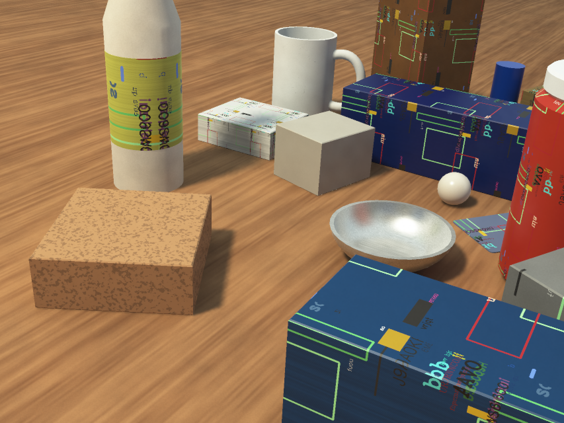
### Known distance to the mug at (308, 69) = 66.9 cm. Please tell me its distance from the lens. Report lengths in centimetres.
66.9 cm.

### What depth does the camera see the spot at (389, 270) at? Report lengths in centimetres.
32.5 cm.

